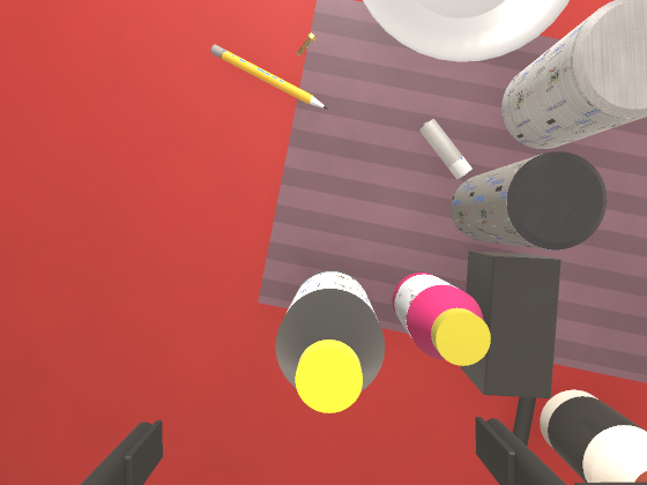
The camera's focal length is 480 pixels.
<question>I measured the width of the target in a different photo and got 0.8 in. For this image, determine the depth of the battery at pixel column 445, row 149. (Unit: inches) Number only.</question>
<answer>14.9</answer>
